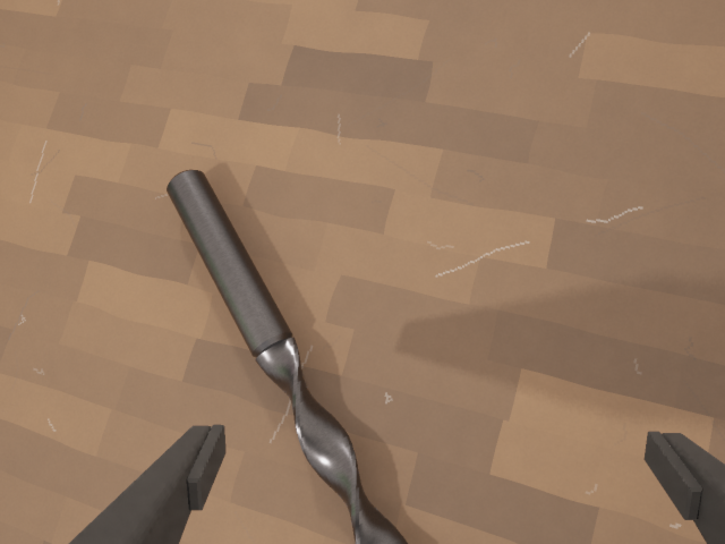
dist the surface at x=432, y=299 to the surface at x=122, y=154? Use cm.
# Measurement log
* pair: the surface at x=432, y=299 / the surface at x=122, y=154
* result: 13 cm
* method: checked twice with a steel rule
13 cm

